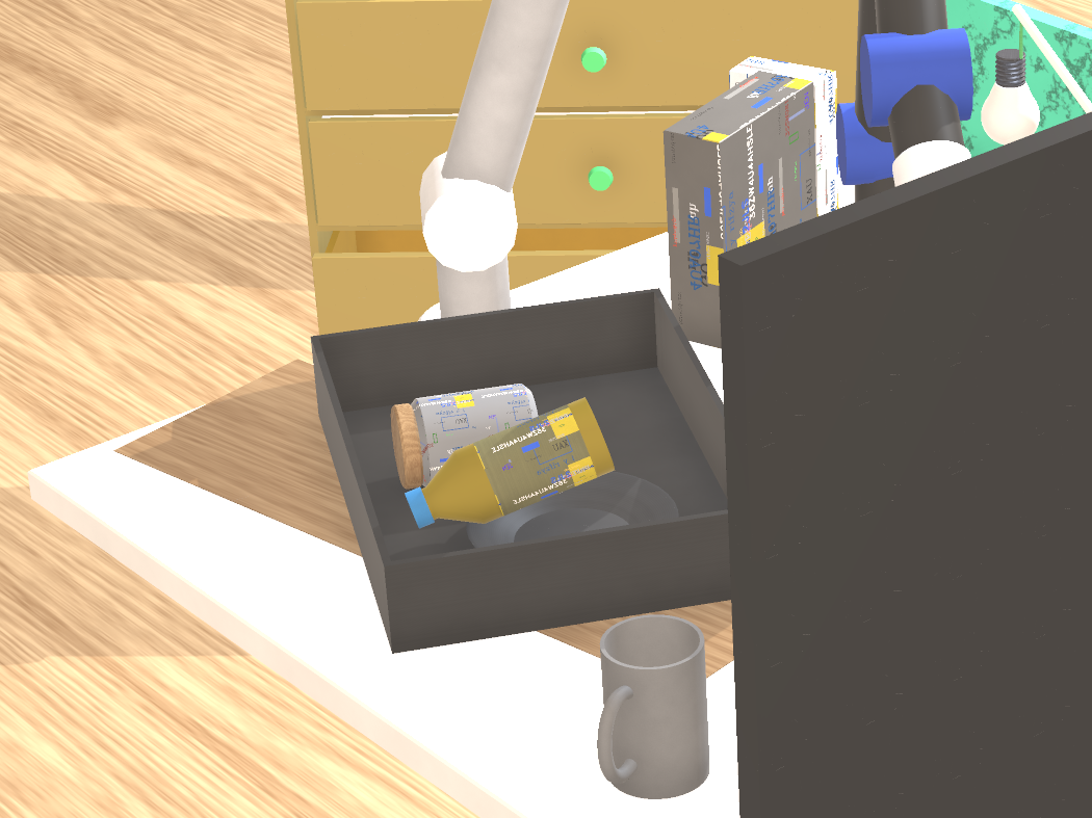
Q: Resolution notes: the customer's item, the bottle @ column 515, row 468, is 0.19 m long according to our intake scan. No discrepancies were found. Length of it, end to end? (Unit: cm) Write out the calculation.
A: True span ≈ 19.0 cm (given)
No estimate is needed, so the answer is 19.0 cm.
